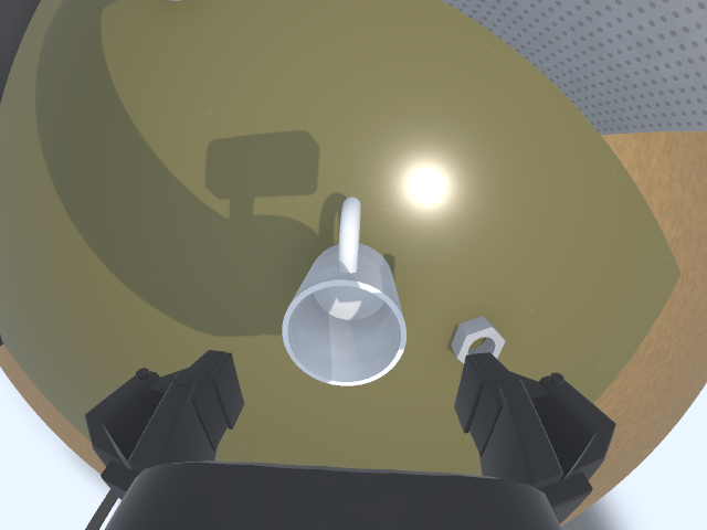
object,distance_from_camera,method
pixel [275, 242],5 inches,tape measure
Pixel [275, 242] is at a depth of 5 inches.
